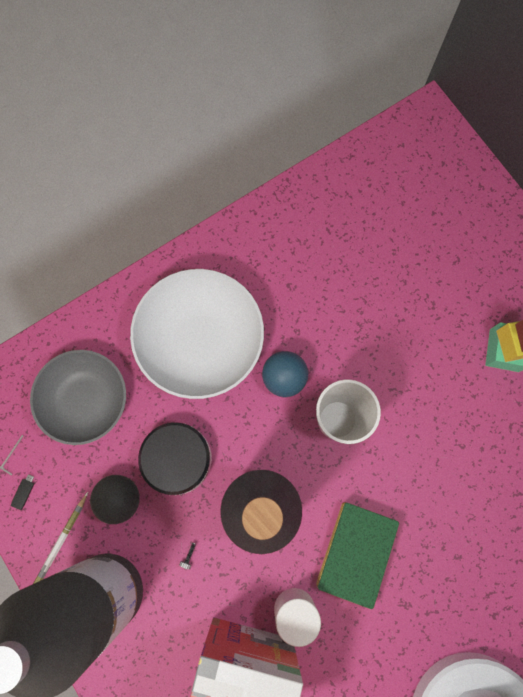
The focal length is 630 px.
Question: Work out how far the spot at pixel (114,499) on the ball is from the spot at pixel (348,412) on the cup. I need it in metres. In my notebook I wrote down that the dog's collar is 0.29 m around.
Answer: The distance from the spot at pixel (114,499) on the ball to the spot at pixel (348,412) on the cup is 0.297 m.

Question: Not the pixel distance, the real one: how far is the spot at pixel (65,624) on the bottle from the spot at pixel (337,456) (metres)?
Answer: The segment joining the spot at pixel (65,624) on the bottle and the spot at pixel (337,456) has a length of 0.383 m.

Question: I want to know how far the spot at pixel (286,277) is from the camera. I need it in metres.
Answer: Along the camera's viewing axis, the spot at pixel (286,277) is 0.821 m out.

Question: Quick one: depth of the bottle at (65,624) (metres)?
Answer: In camera coordinates, the bottle at (65,624) has a depth of 0.494 m.

